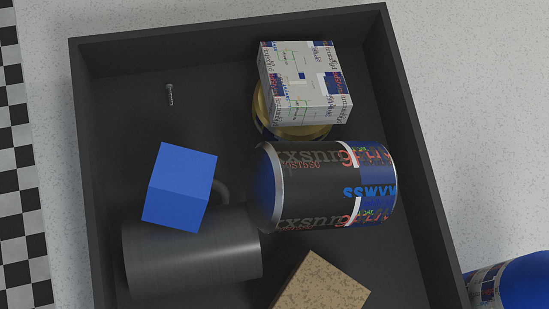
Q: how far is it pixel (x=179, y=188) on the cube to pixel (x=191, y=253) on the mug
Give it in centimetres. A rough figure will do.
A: 6cm.
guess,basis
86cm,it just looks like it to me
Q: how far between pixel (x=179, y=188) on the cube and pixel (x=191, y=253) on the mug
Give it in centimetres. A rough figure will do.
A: 6cm.
